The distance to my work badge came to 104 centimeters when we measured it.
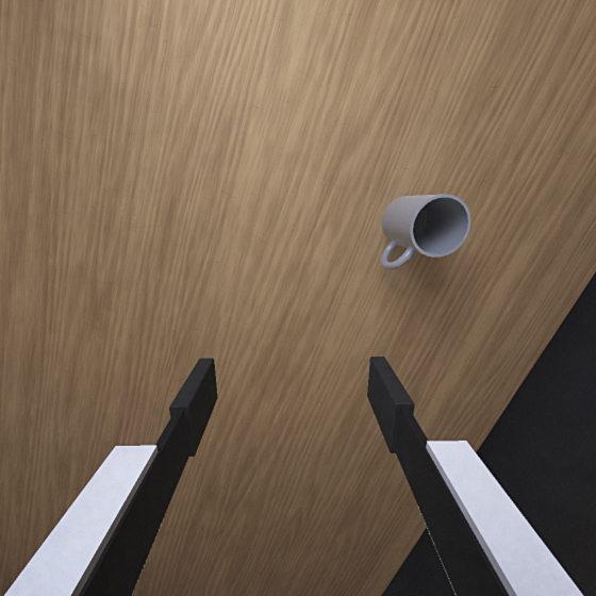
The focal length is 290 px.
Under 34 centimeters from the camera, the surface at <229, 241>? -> No
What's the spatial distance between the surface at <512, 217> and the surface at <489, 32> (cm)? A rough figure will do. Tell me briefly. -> Somewhere around 23 centimeters.
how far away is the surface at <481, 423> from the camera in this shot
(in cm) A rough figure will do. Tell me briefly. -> 54 centimeters from the camera.
